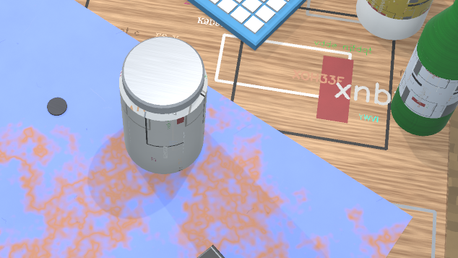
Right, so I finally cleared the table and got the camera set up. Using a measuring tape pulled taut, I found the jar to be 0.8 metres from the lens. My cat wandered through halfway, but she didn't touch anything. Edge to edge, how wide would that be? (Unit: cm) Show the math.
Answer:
Depth ≈ 80.0 cm, as given
Endpoints: (121, 105), (205, 105)
Size in pixels = 205 − 121 = 84 px
Focal length ≈ 900 px
True size = depth × size in pixels / focal length = 80.0 × 84 / 900 = 7.5 cm
